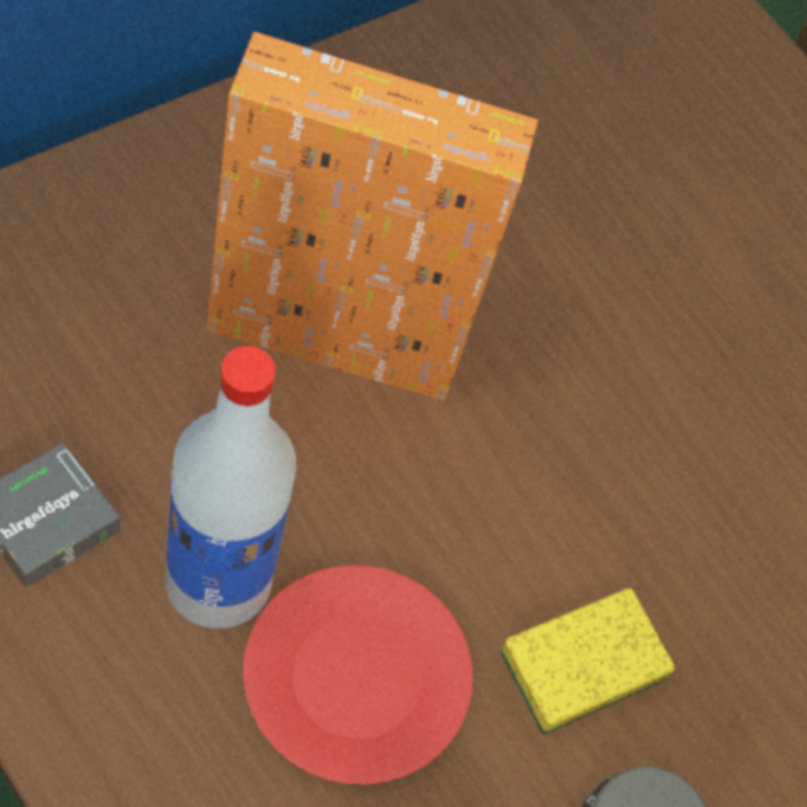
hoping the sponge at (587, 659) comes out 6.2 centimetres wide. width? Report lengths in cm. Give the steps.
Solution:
Distance from the camera ≈ 120.8 cm
Edges: (567, 614), (607, 704)
Apparent size = √((607 - 567)² + (704 - 614)²) = 98 px
Focal length ≈ 1670 px
Real size = distance from the camera · apparent size / focal length = 120.8 · 98 / 1670 = 7.1 cm
